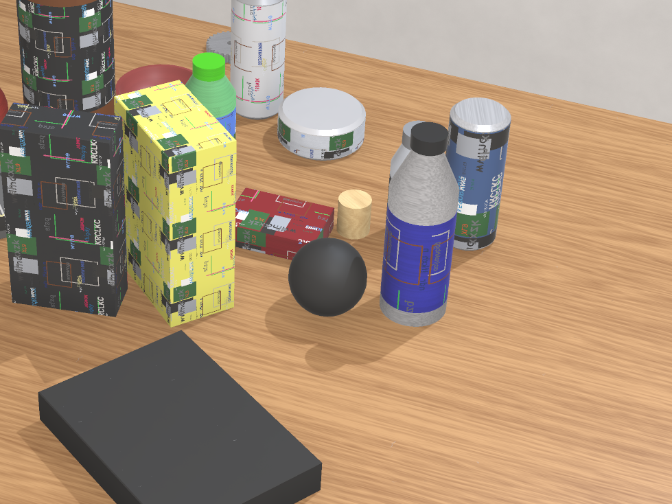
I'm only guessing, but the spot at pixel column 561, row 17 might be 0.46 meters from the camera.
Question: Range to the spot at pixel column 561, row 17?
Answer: 1.87 meters.

